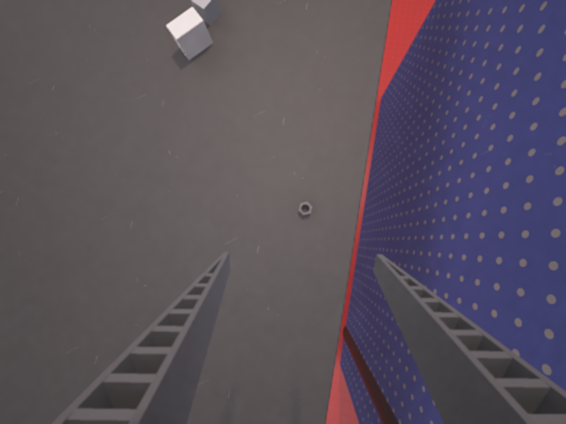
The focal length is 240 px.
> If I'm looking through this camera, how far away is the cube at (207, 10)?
41 cm
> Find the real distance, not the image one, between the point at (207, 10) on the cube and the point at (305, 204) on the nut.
37 cm
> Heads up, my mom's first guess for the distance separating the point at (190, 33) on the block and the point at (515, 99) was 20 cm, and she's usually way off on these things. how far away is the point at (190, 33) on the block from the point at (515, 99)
50 cm
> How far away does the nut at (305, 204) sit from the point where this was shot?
37 cm
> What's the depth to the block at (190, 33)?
39 cm
